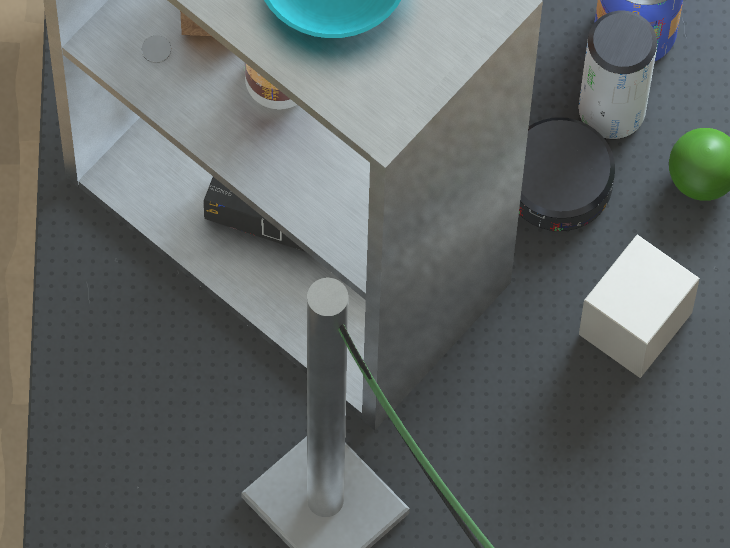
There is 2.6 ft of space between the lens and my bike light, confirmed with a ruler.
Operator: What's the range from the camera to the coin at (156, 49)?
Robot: 10.8 ft
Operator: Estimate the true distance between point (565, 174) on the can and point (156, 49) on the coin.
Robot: 1.3 ft
